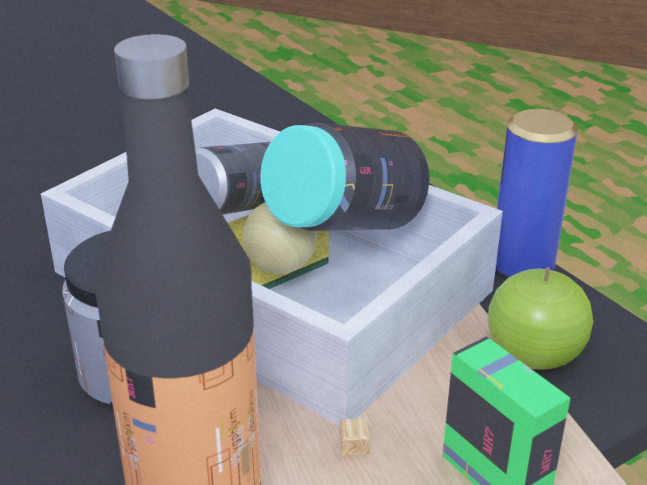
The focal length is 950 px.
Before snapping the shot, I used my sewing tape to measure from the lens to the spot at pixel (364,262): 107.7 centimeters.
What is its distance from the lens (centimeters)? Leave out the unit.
107.7
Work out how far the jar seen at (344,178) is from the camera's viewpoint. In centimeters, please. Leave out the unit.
87.7
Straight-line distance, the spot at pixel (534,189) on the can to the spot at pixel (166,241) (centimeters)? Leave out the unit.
51.8
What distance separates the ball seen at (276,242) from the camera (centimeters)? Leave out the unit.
94.4
